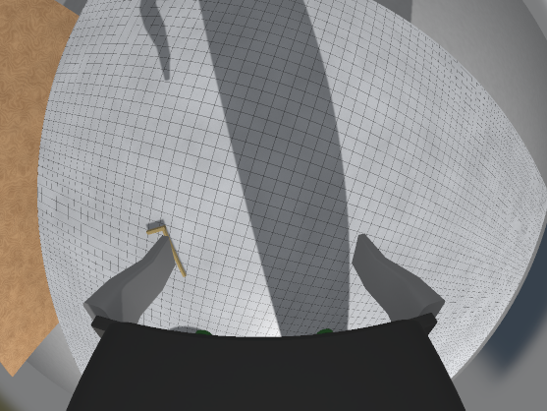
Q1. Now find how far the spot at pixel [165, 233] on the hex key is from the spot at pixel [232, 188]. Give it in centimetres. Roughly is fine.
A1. 8 cm

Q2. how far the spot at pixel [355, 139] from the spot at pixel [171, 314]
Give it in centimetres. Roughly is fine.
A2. 27 cm

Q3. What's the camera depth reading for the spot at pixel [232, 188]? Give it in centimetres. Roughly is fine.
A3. 19 cm

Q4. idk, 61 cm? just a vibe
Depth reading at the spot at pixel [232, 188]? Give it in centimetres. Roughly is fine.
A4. 19 cm

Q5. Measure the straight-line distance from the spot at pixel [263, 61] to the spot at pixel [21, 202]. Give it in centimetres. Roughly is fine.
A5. 58 cm

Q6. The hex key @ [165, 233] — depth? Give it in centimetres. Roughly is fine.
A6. 19 cm

